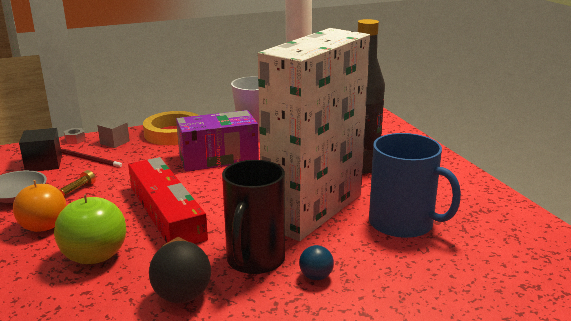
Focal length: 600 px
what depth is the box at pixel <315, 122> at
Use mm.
722 mm

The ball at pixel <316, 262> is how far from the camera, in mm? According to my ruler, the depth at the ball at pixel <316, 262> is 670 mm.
670 mm

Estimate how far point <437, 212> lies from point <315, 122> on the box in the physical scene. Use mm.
238 mm

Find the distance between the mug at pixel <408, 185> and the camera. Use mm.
741 mm

